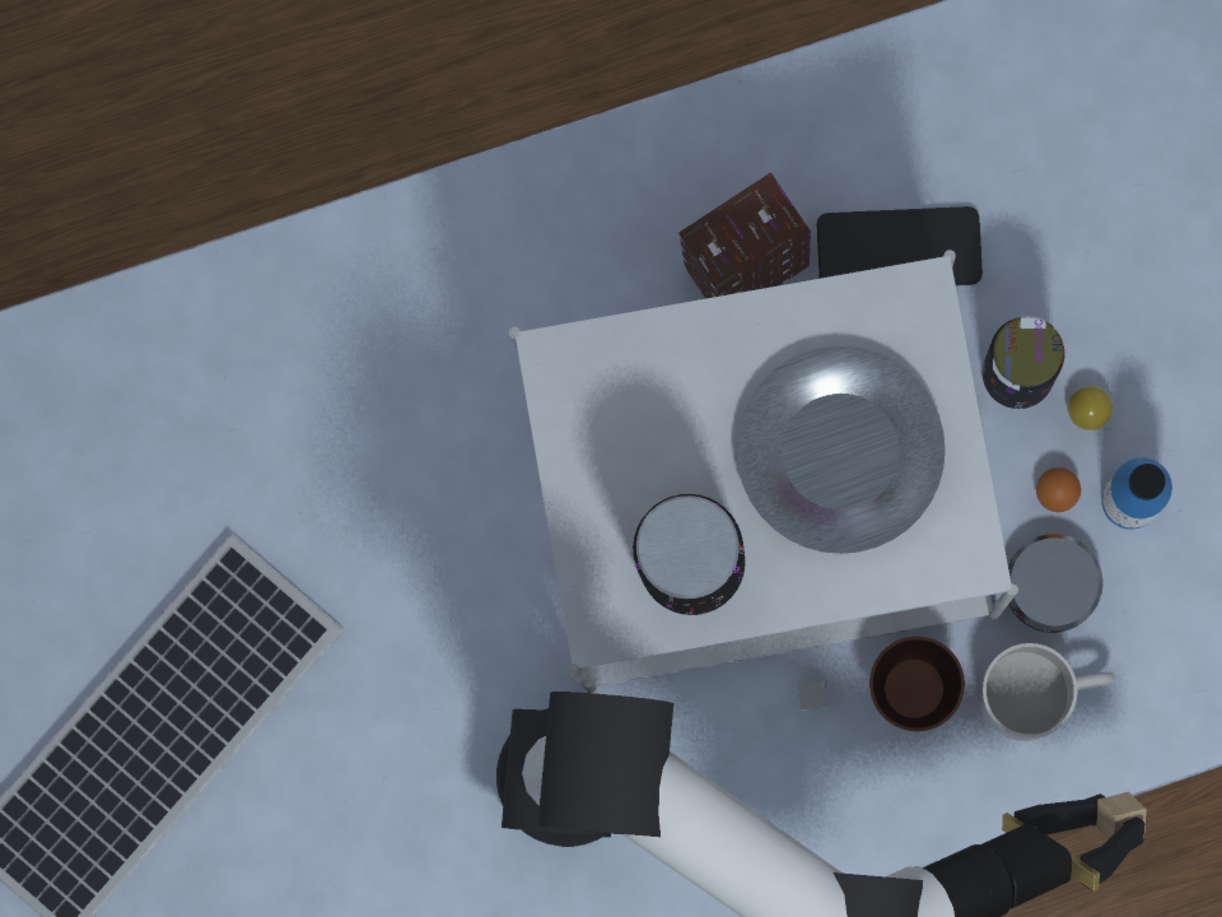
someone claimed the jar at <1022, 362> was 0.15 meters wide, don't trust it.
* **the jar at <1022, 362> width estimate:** 0.06 meters
